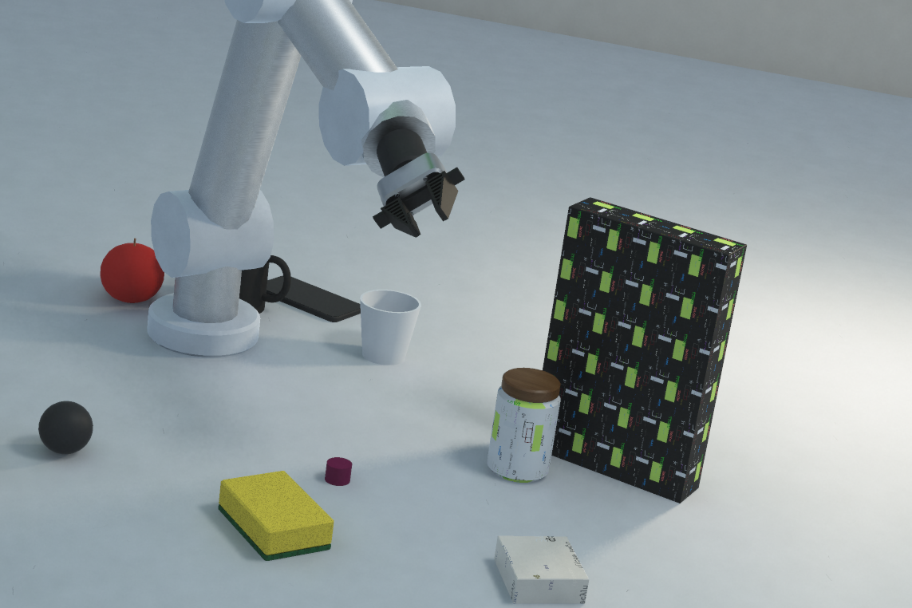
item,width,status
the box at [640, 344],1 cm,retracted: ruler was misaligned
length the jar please 13 cm
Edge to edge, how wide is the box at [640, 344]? 20 cm
